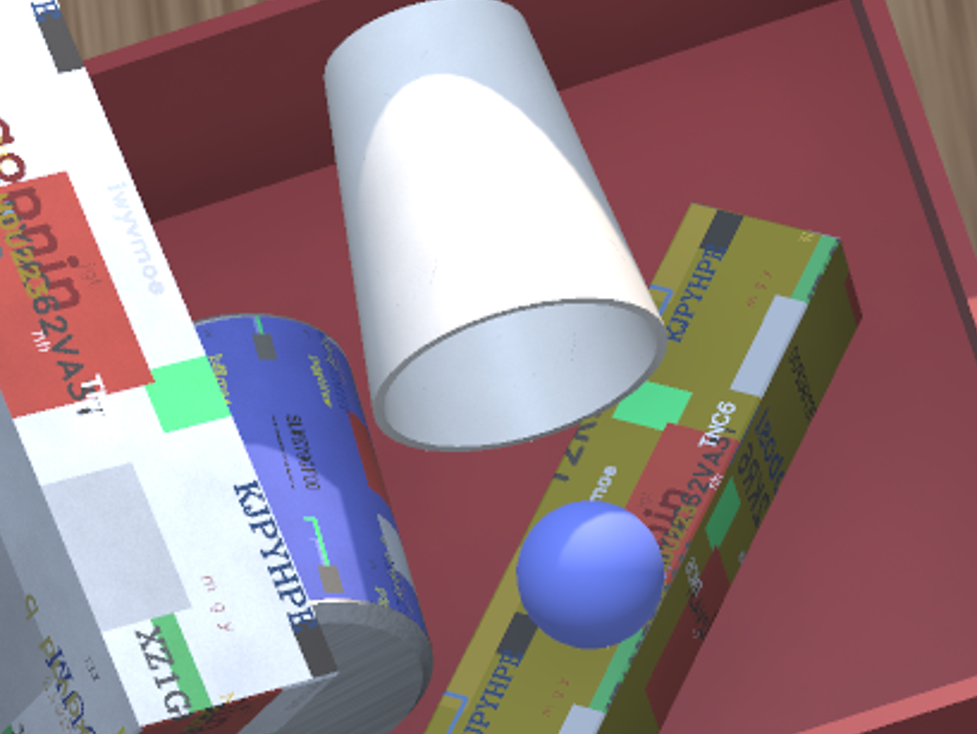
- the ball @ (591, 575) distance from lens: 2.2 m
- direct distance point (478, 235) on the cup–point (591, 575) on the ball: 0.1 m
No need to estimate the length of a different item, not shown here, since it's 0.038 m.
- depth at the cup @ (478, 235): 2.2 m
